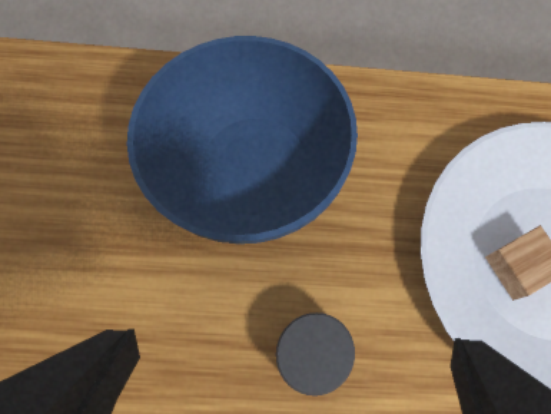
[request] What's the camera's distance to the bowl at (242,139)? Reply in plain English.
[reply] It's about 28.7 cm away.
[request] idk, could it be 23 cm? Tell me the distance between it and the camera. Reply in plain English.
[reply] It's 28.7 cm away.
